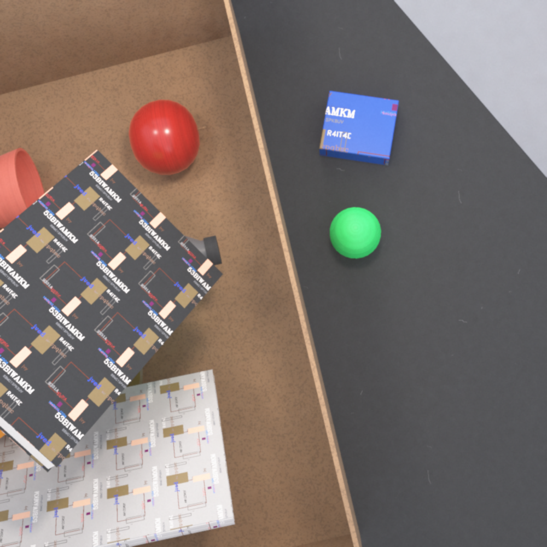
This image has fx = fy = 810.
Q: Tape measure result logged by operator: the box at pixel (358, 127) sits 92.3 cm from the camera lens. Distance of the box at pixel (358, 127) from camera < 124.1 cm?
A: Yes.
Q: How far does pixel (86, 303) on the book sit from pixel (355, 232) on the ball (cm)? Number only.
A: 30.9
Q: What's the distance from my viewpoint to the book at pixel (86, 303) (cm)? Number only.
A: 71.1
